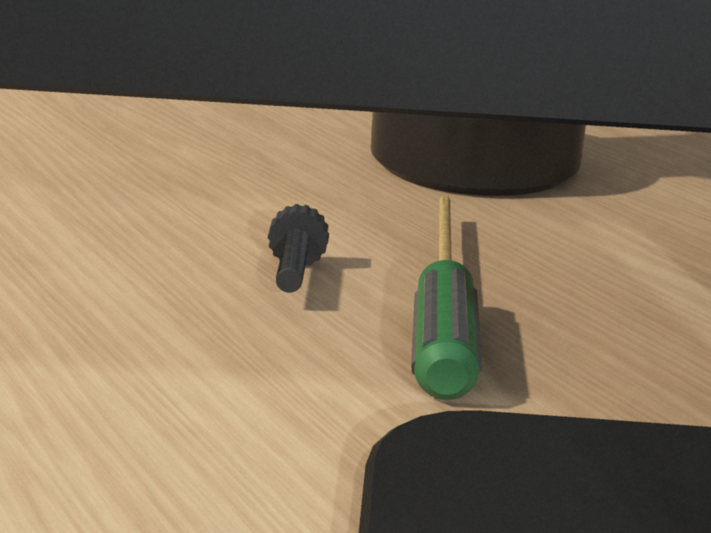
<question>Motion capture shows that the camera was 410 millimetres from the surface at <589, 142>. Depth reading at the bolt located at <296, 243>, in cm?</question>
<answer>28.5</answer>
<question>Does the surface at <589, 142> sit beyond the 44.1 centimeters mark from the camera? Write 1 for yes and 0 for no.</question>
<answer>0</answer>
